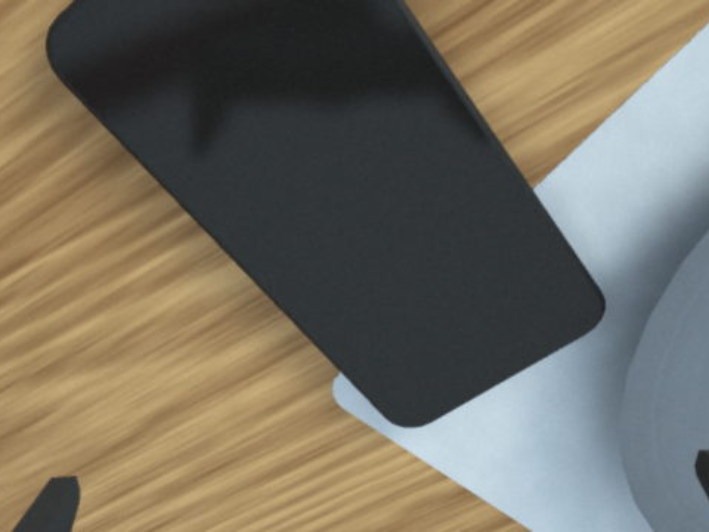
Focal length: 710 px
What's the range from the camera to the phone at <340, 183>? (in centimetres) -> 18.4 centimeters
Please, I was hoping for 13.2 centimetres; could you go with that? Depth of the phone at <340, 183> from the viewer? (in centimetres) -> 18.4 centimeters
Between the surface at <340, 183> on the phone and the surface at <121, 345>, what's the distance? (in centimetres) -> 8.8 centimeters
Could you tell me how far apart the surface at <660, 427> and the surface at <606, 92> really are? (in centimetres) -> 10.6 centimeters
